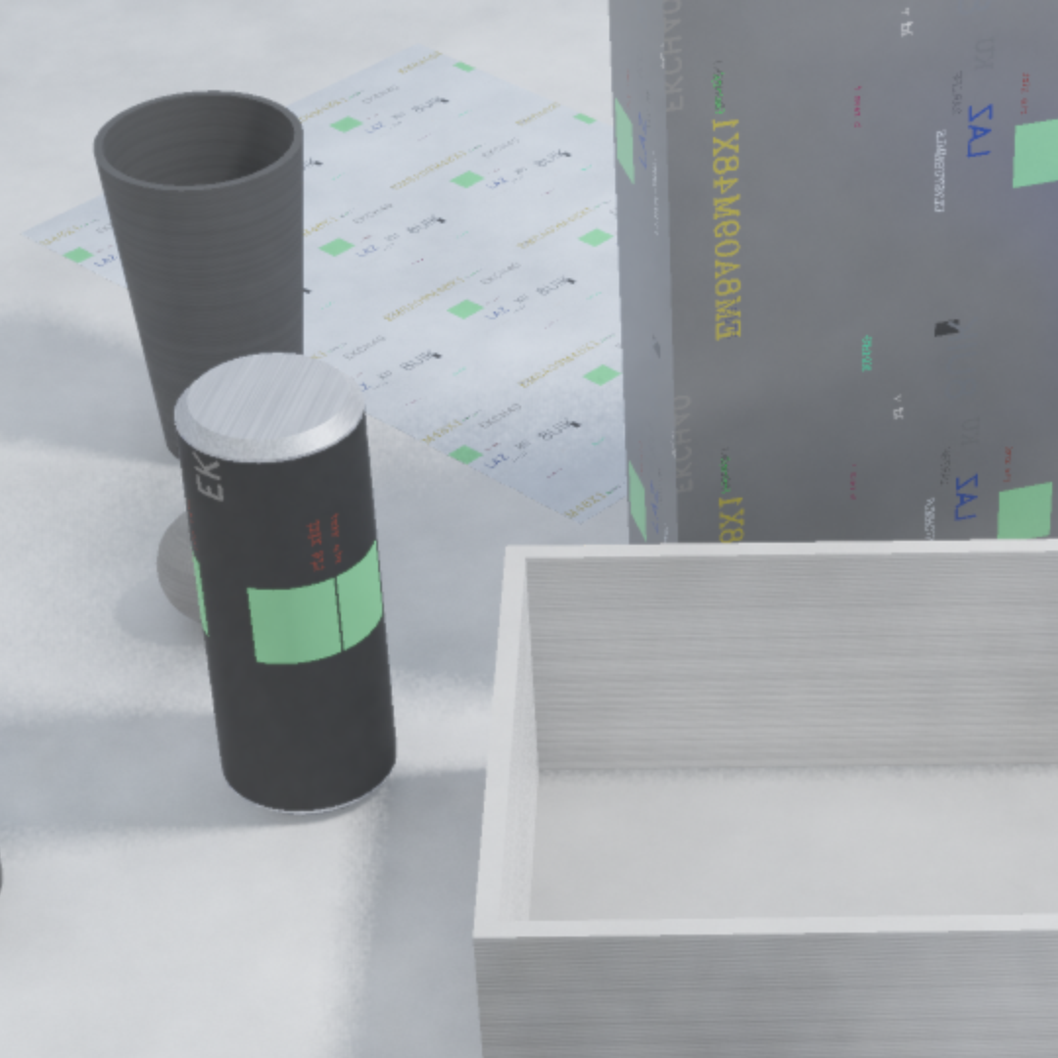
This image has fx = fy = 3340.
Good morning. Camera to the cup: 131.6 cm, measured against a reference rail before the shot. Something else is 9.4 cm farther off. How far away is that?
141 cm
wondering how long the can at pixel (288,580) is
16.9 cm
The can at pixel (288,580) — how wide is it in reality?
6.2 cm
